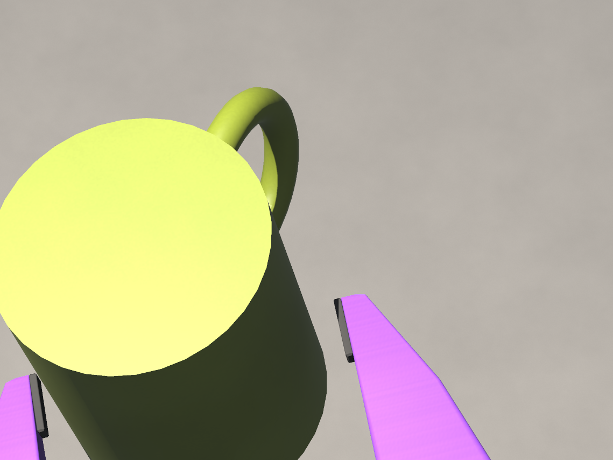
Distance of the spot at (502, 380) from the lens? ~1844 mm
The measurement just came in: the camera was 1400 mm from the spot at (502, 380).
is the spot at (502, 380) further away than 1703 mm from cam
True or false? False
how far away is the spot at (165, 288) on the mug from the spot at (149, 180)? ~24 mm
